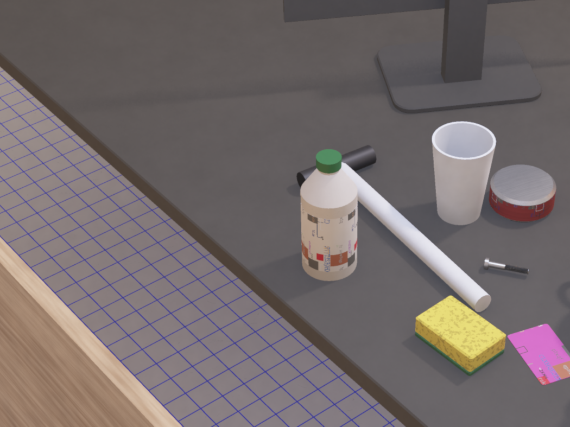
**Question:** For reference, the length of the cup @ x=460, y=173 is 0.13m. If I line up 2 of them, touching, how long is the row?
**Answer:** 0.26m.

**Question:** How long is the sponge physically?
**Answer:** Approx. 0.09m.

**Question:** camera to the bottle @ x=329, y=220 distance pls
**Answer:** Approx. 1.57m.

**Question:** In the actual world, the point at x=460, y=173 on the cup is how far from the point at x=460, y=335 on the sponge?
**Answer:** Approx. 0.23m.

